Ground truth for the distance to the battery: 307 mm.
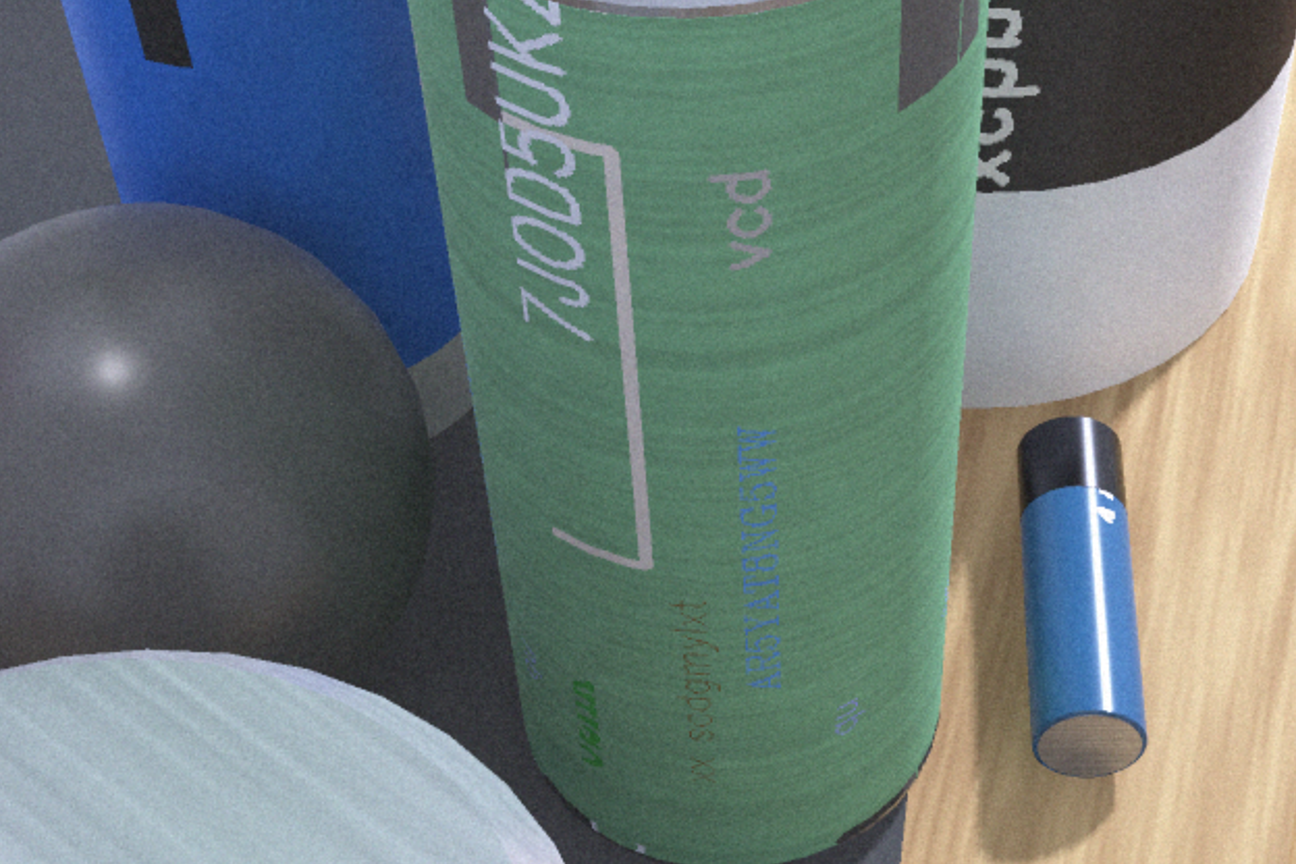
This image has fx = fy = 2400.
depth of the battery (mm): 307
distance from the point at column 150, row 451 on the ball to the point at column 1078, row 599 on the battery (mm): 117
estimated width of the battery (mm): 14
